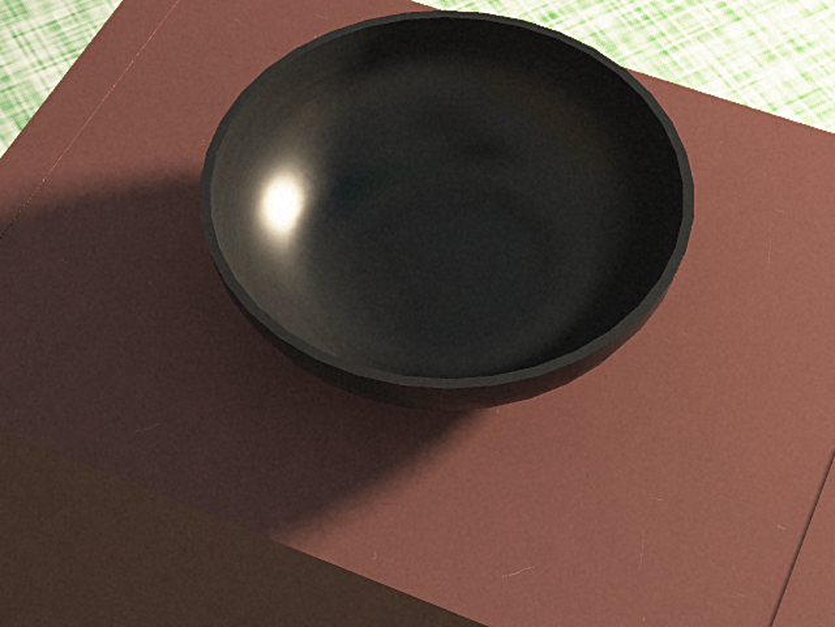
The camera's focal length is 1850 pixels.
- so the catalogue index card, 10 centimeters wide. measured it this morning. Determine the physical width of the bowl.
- 13.6 centimeters
